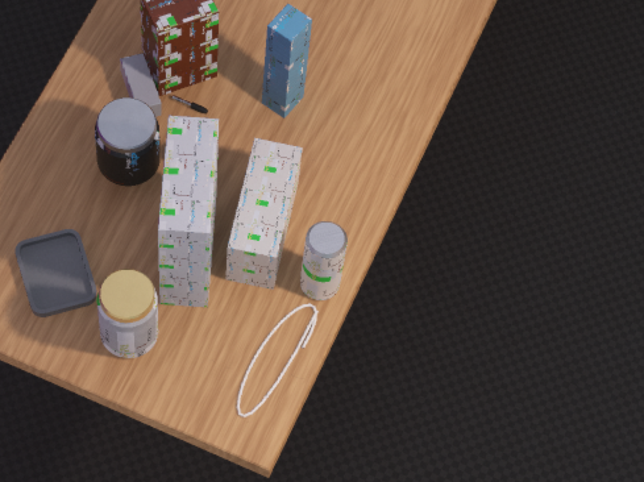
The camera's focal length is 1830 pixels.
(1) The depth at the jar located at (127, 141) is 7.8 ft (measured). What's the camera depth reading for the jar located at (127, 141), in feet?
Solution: According to the information above, 7.8 ft.
